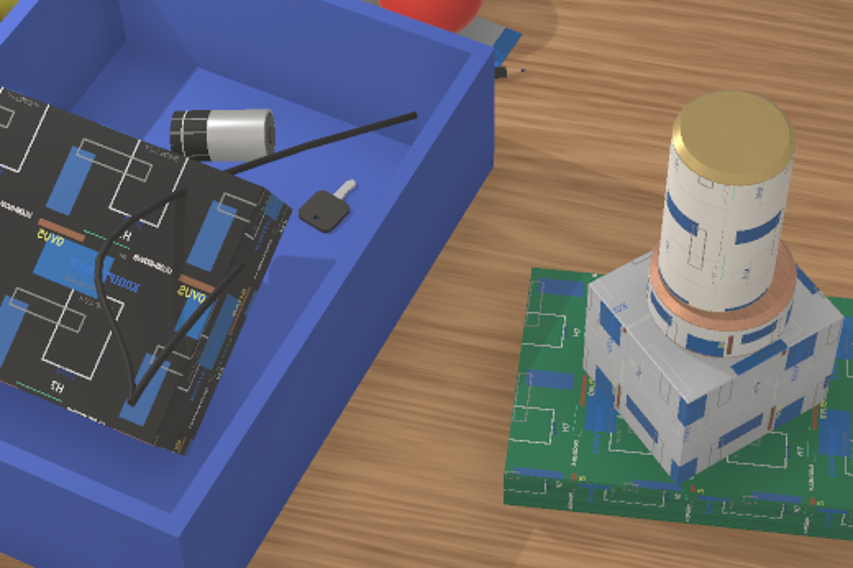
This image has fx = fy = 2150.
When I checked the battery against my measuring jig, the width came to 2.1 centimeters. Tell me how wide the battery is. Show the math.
Actual size ≈ 2.1 cm (as stated)
Answer: 2.1 cm
